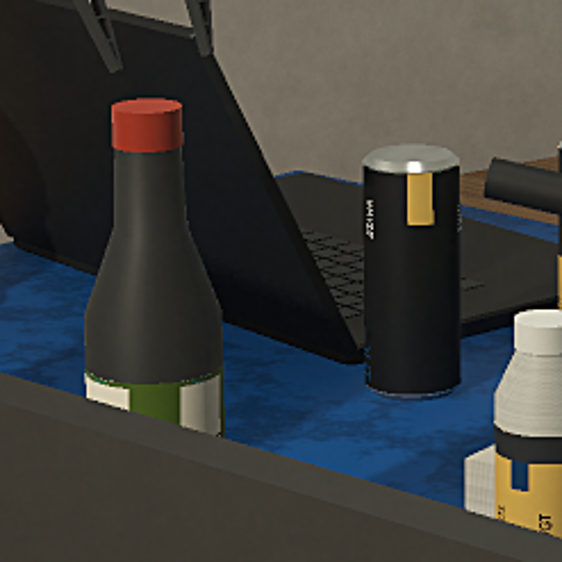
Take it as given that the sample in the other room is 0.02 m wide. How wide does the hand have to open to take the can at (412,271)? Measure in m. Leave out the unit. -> 0.05
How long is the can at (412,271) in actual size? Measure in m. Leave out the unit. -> 0.14
